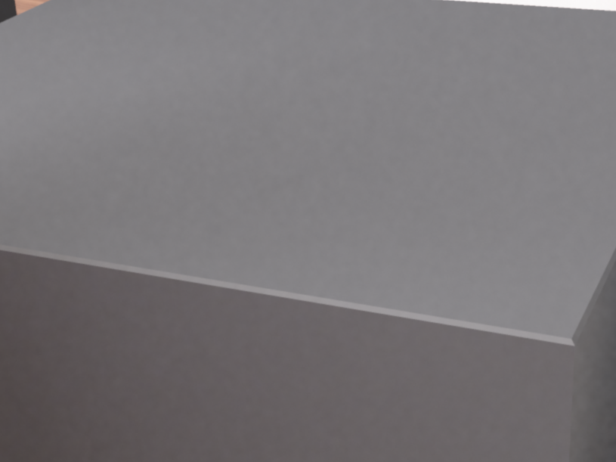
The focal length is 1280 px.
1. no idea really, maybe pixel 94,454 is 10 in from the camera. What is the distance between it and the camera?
Approximately 10.8 in.
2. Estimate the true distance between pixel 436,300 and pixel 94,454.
Approximately 3.5 in.
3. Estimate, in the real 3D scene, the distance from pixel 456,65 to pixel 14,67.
Approximately 5 in.
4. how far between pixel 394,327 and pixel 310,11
Approximately 7.9 in.
